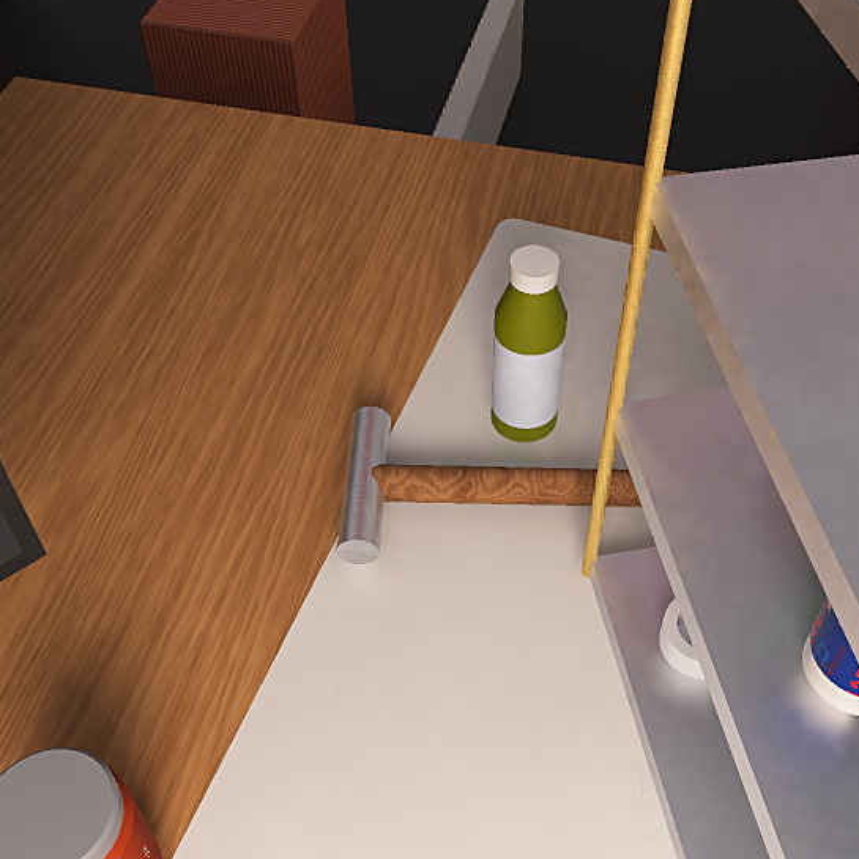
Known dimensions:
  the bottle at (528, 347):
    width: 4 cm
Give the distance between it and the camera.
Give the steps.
Actual size ≈ 4.0 cm (from the question)
Edge pixels: (494, 341), (563, 346)
Size in the image = √((563 − 494)² + (346 − 341)²) = 69 px
Focal length ≈ 1120 px
Distance = focal length × actual size ÷ size in the image = 1120 × 4.0 ÷ 69 = 64.9 cm
